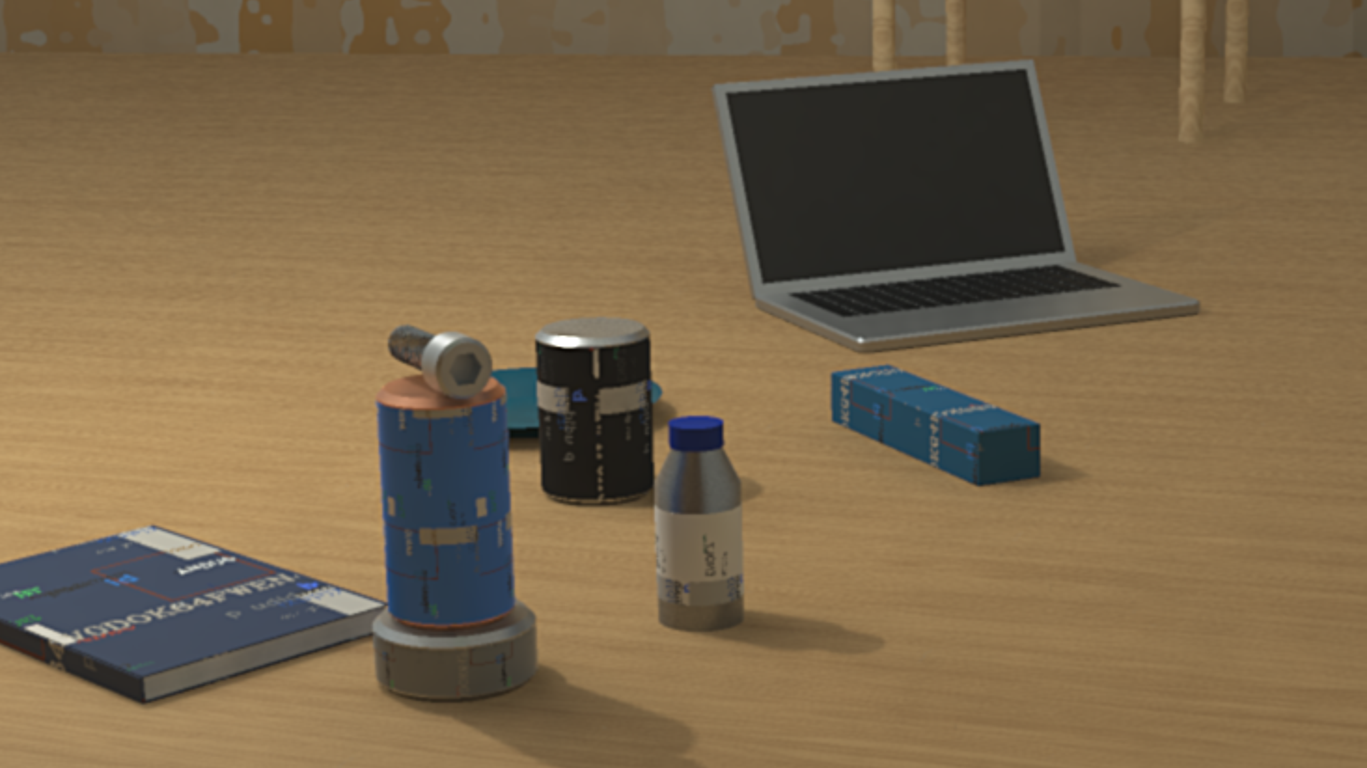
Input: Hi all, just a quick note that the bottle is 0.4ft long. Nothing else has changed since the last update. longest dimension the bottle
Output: 0.4ft
